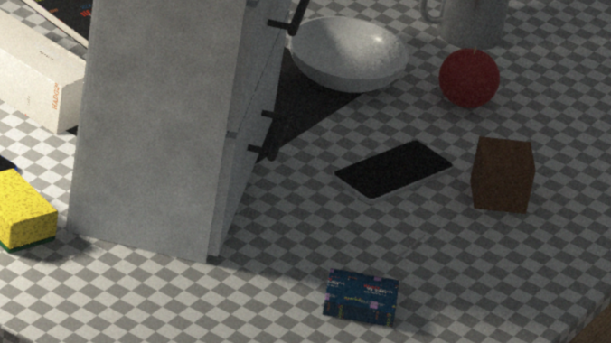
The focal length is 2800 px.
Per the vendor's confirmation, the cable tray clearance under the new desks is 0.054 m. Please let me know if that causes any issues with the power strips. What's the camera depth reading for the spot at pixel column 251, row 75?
3.11 m
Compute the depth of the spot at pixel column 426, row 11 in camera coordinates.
3.67 m
